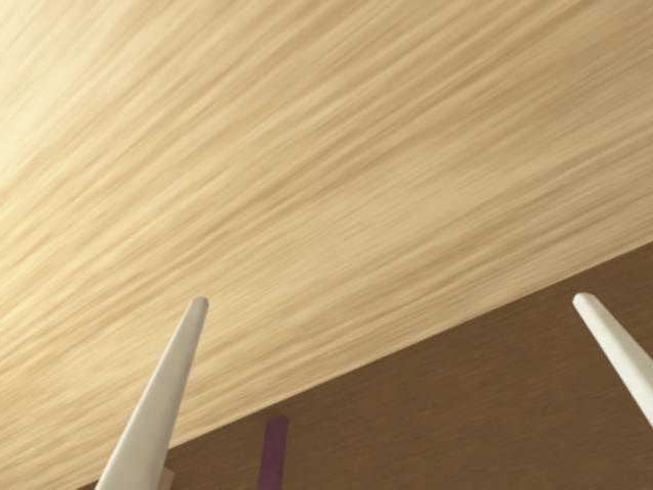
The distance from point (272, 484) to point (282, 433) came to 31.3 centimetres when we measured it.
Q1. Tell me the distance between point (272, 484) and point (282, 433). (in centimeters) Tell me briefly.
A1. The straight-line distance between point (272, 484) and point (282, 433) is 31.3 centimetres.

